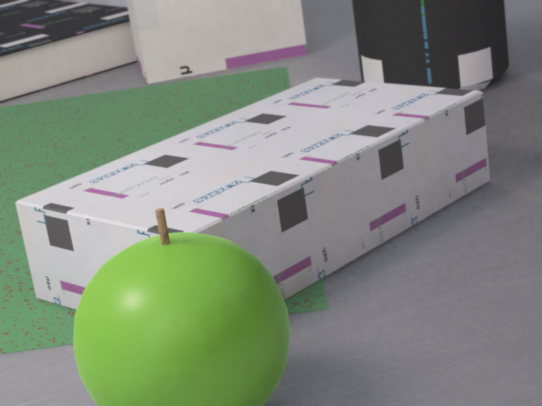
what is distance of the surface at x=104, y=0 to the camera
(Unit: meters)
~6.107 m

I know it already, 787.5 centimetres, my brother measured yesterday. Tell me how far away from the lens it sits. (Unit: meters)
7.875 m

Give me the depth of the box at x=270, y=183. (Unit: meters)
~0.552 m

